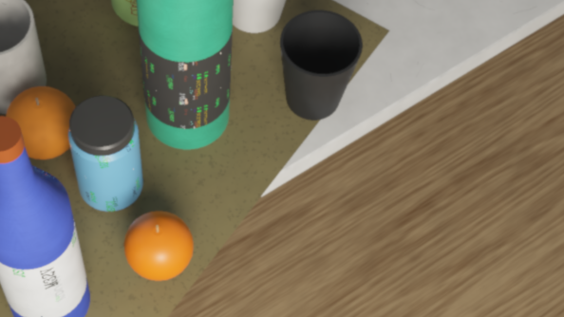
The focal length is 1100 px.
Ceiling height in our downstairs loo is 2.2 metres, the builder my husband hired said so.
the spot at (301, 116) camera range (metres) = 1.157
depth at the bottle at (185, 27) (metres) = 0.954
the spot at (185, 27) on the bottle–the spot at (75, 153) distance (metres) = 0.163
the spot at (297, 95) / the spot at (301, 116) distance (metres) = 0.042
